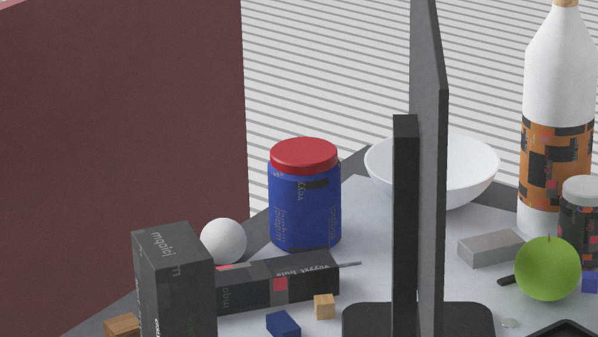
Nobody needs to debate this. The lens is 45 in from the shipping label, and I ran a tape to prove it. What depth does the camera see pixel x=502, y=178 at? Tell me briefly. 142.9 in.
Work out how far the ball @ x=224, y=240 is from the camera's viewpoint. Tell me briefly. 67.7 in, roughly.
